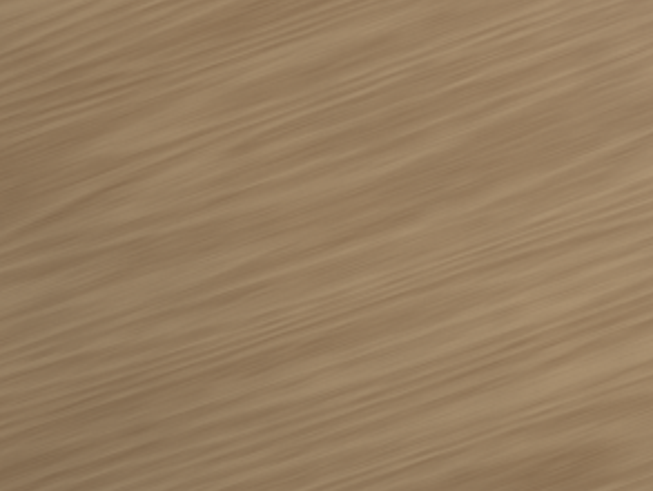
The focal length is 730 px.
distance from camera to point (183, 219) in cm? 16.4 centimeters
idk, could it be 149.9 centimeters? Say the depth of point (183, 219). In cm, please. 16.4 centimeters
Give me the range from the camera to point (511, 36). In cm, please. 15.8 centimeters
